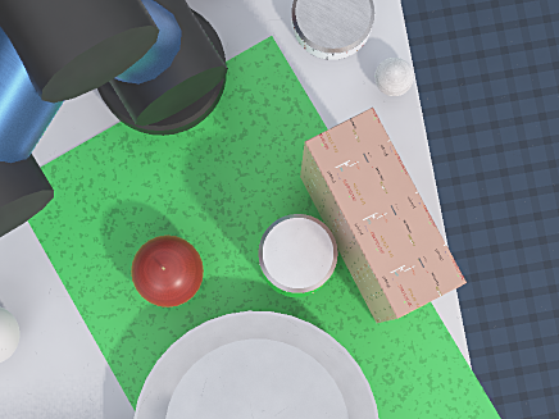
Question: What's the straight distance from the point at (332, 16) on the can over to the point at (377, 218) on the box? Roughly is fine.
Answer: Around 0.29 meters.

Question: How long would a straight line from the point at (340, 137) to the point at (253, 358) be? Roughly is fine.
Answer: Around 0.29 meters.

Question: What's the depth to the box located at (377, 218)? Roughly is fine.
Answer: Around 0.98 meters.

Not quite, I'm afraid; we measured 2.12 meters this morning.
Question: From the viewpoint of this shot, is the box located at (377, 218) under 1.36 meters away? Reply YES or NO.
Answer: NO.

